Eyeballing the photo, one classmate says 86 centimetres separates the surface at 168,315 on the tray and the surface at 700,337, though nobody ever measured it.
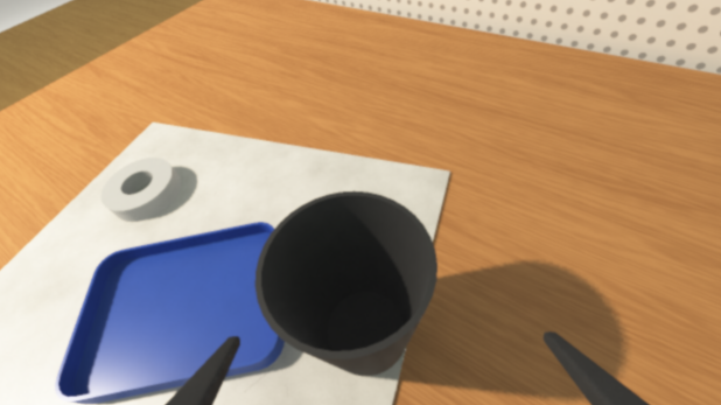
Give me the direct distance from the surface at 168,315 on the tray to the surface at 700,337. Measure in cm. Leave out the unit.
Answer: 37.5
